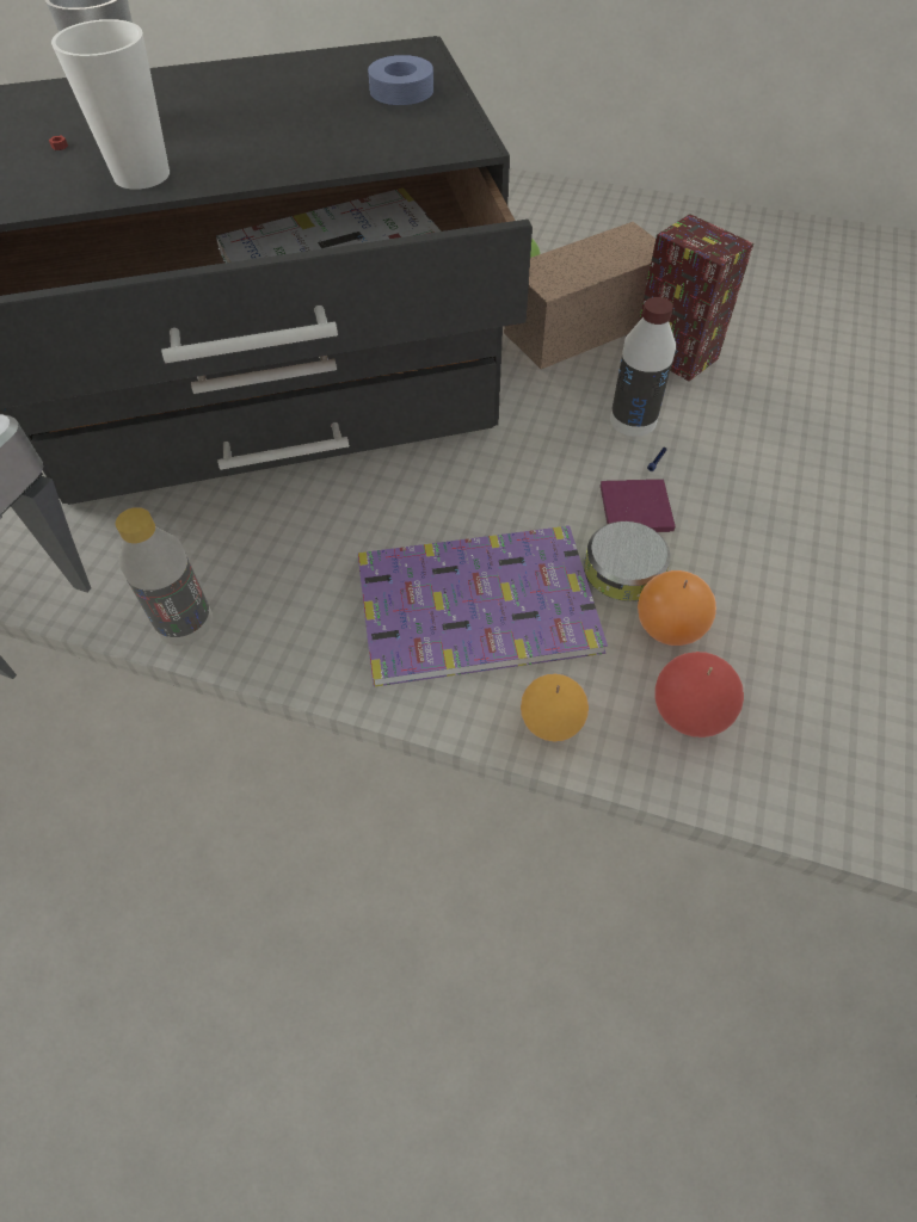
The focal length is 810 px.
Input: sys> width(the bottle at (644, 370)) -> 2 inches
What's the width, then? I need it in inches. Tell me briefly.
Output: From what you told me, 2 inches.
